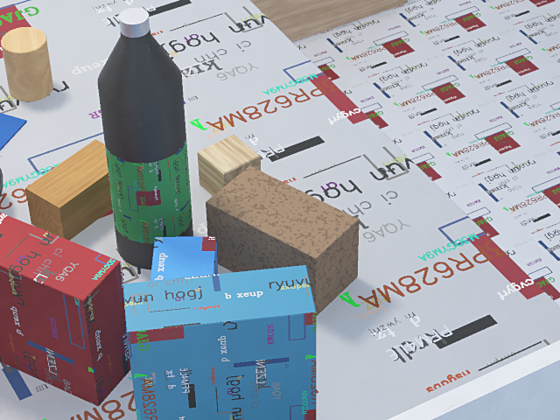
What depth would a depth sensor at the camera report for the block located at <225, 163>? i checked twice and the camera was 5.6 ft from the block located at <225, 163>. 5.6 ft
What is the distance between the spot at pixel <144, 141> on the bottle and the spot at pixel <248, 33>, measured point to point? 1.7 ft
